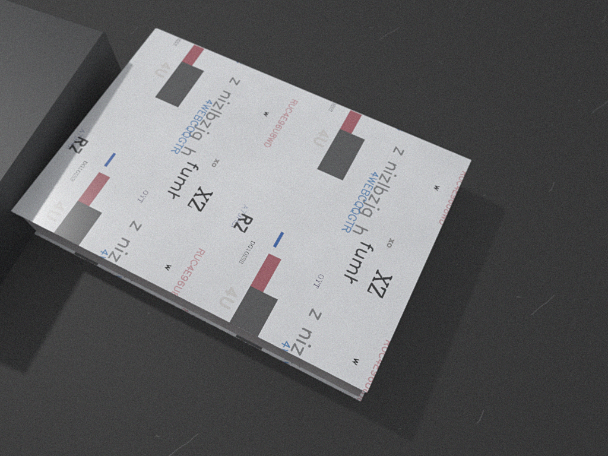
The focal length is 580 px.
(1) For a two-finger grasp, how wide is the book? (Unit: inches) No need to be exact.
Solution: 6 in
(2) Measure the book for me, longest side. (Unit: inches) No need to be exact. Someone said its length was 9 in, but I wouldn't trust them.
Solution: 8 in
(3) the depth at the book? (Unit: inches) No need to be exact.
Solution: 13 in
